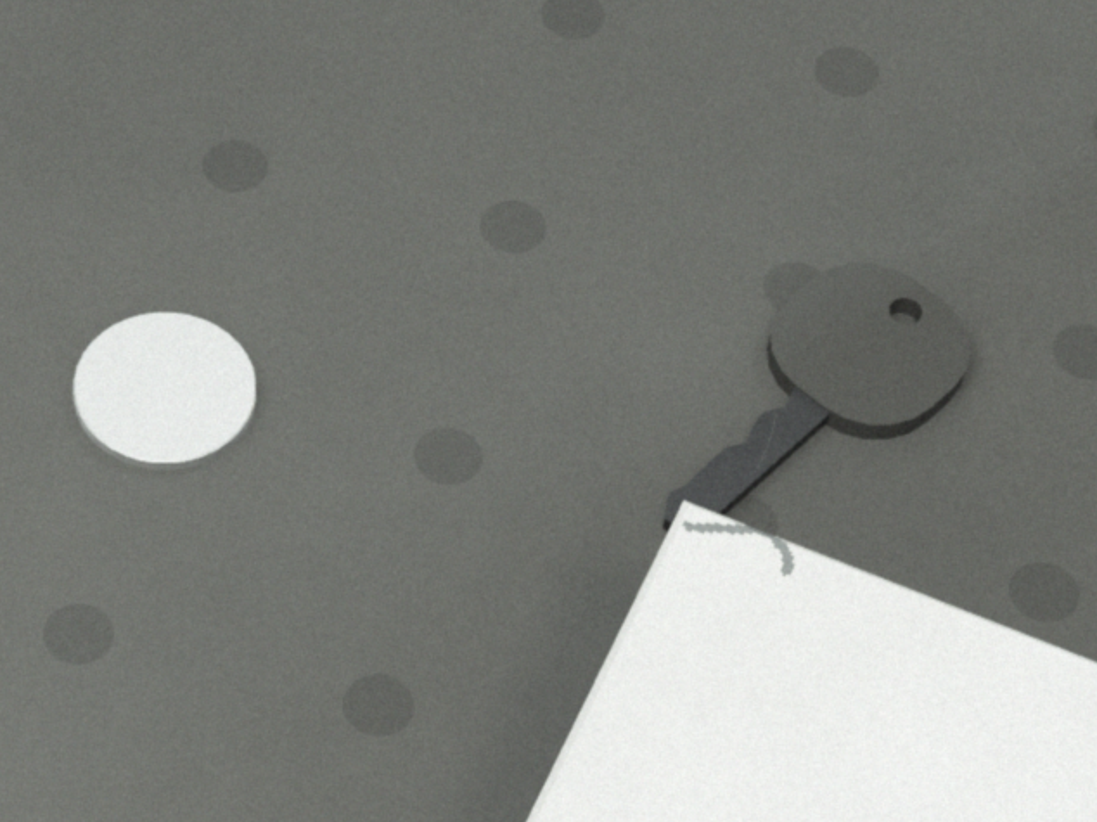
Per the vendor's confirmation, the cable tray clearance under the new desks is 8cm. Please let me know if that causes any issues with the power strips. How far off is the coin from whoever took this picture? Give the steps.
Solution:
True size ≈ 2.2 cm
Endpoints: (73, 391), (255, 391)
Apparent size = 255 − 73 = 182 px
Focal length ≈ 3890 px
Depth = focal length × true size ÷ apparent size = 3890 × 2.2 ÷ 182 = 47.0 cm
